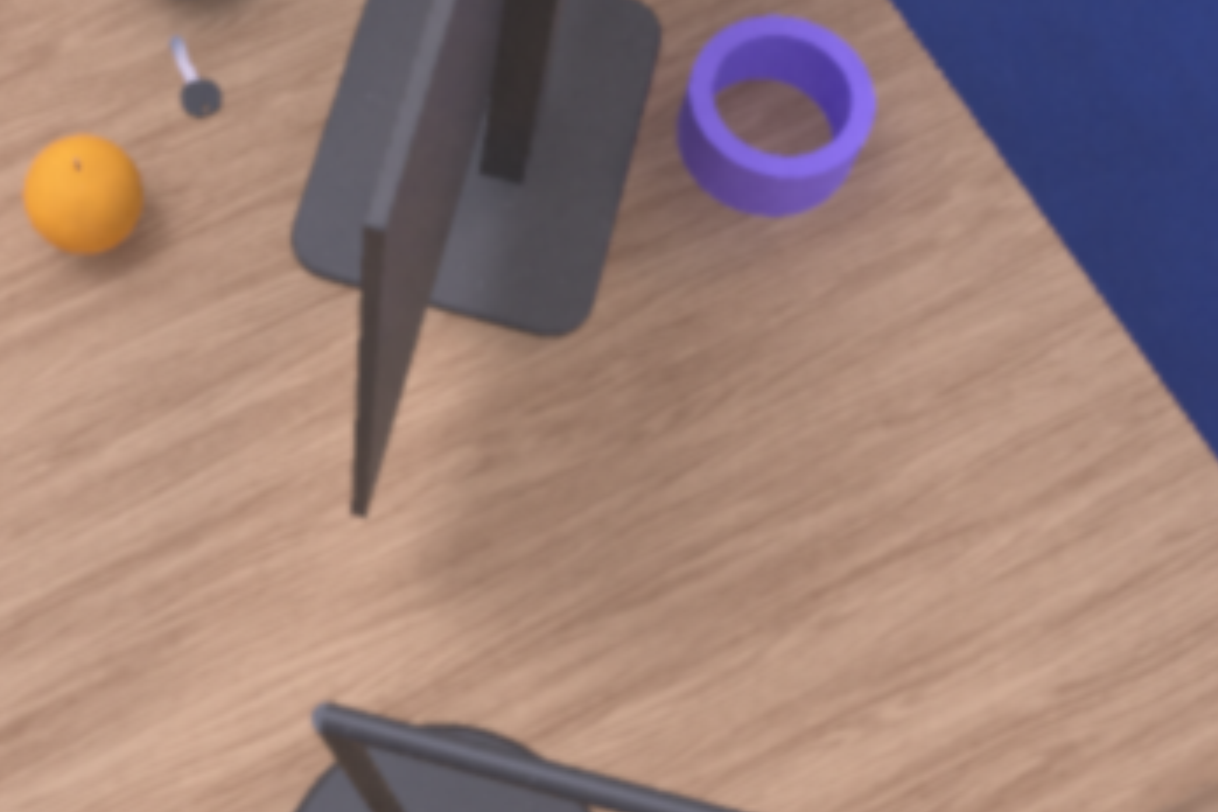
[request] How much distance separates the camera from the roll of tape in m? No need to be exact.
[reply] 1.19 m
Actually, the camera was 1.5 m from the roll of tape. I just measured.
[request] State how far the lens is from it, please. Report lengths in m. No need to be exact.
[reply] 1.5 m
